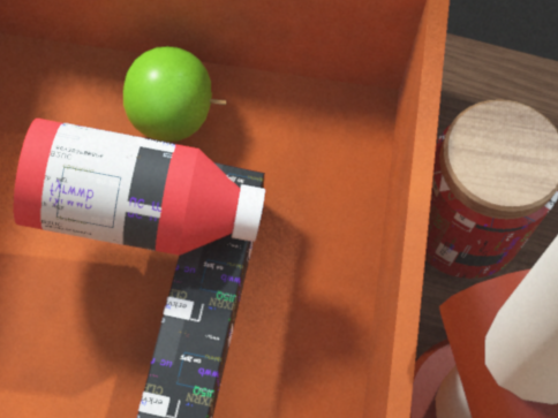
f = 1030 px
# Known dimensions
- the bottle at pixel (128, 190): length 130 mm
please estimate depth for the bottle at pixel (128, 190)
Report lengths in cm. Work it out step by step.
Physical size = 13.0 cm, as given
Endpoints: (17, 169), (260, 215)
Size in pixels = √((260 - 17)² + (215 - 169)²) = 247 px
Distance from the camera = focal length · physical size / size in pixels = 1030 · 13.0 / 247 = 54.2 cm
